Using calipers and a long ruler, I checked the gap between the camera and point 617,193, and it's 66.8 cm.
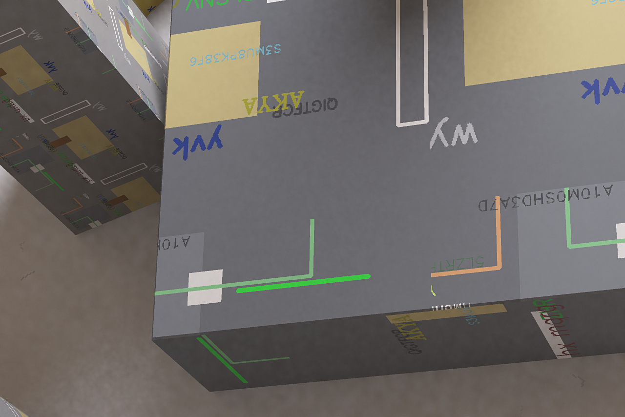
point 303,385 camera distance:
74.9 cm.
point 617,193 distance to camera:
66.8 cm.
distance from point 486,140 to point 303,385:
13.5 cm.
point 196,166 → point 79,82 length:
5.9 cm.
